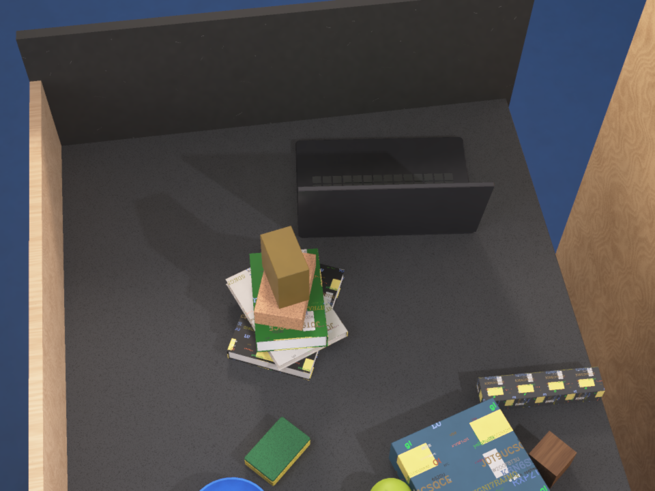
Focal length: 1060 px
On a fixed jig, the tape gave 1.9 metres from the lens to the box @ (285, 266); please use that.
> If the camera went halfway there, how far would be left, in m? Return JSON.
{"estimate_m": 0.95}
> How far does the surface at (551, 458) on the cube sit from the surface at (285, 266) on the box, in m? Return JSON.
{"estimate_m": 0.59}
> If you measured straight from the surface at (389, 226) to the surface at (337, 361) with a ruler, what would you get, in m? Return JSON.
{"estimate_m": 0.31}
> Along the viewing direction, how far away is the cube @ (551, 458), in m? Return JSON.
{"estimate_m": 1.9}
